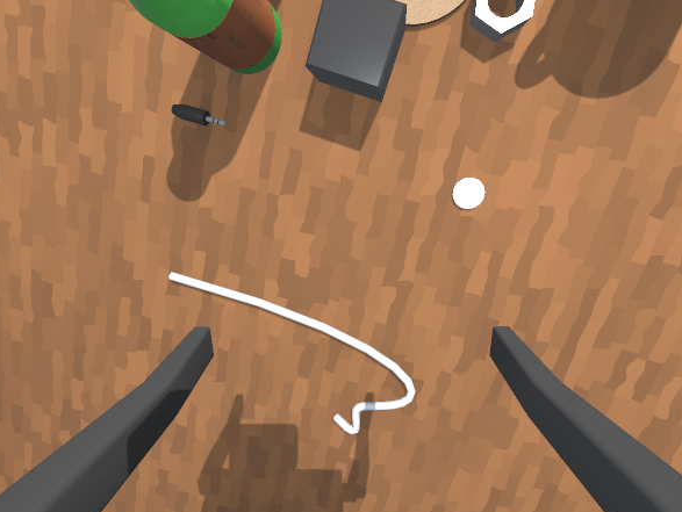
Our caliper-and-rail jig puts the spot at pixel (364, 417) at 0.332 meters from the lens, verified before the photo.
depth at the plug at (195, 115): 0.28 meters
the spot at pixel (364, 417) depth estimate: 0.332 meters
